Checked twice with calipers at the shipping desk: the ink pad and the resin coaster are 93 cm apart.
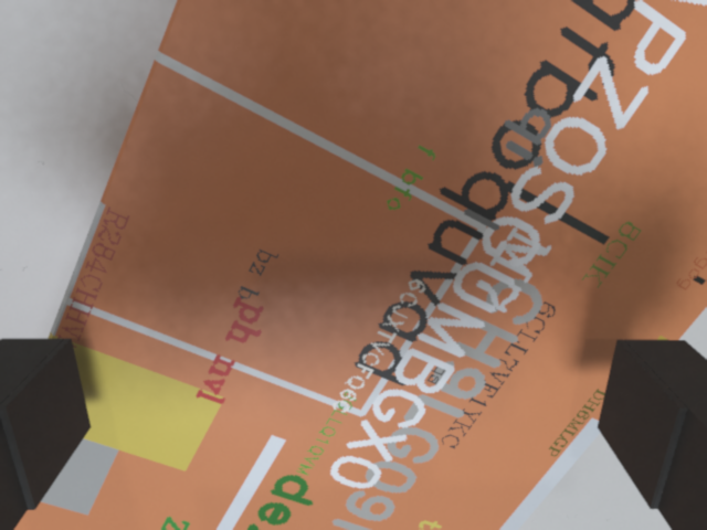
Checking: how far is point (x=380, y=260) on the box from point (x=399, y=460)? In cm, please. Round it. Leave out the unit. 5
